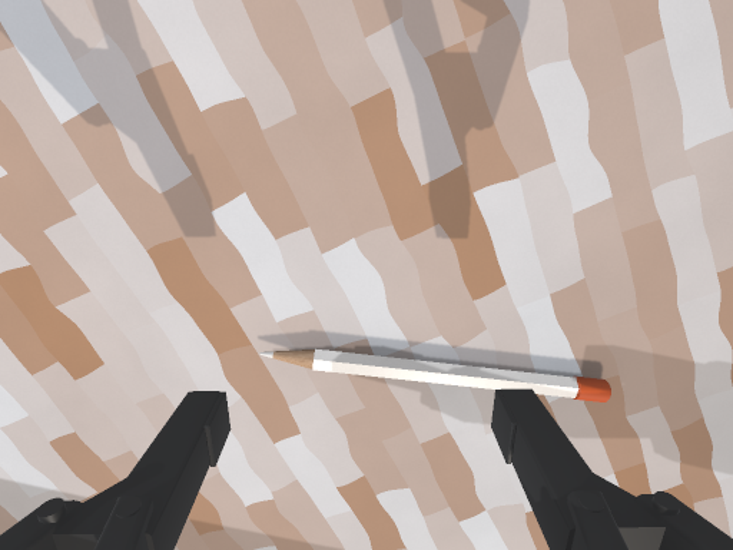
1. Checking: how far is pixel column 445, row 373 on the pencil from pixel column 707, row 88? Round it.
roughly 0.13 meters
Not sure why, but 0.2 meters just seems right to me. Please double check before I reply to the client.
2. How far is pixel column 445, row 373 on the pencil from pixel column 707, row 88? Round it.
roughly 0.13 meters
